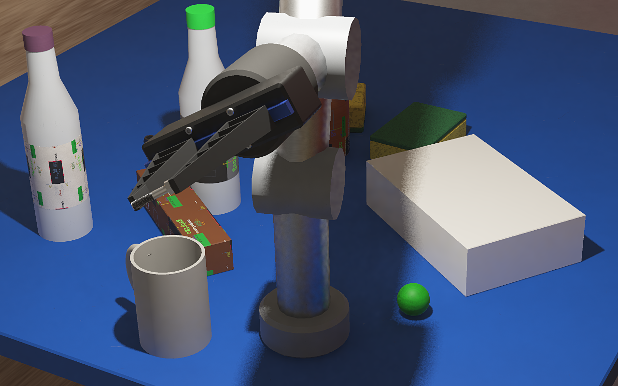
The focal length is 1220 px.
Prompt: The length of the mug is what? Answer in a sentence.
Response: Along its longest axis, the mug measures 0.114m.

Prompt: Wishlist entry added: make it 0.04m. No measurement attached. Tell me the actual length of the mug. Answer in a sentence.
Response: The true length of the mug, not its pixel size, is 0.114m.

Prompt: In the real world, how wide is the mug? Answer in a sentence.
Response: The span of the mug from edge to edge is 0.067m.

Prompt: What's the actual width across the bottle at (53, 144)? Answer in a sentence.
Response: The span of the bottle at (53, 144) from edge to edge is 0.059m.

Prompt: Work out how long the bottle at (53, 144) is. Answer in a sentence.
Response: The overall length of the bottle at (53, 144) works out to 0.236m.

